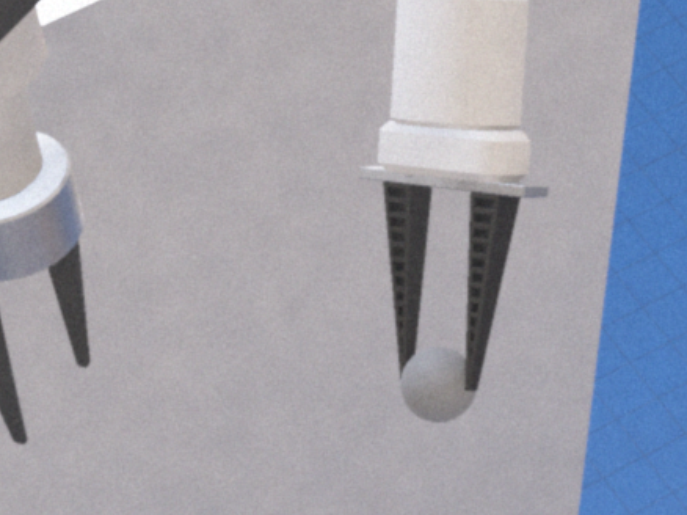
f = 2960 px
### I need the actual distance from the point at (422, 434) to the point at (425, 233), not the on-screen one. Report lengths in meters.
The Euclidean distance from the point at (422, 434) to the point at (425, 233) measures 0.67 meters.

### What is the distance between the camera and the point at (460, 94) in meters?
The scene depth at the point at (460, 94) is 1.51 meters.

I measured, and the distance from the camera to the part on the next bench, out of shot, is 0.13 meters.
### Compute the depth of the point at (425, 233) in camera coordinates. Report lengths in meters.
Along the camera's viewing axis, the point at (425, 233) is 1.57 meters out.

